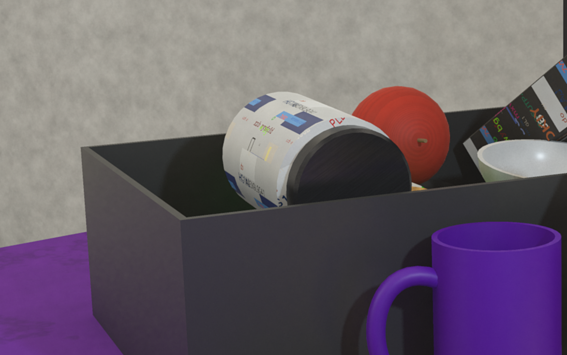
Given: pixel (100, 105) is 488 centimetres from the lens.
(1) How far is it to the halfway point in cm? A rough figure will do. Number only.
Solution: 244
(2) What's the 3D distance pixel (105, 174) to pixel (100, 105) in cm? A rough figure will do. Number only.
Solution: 395
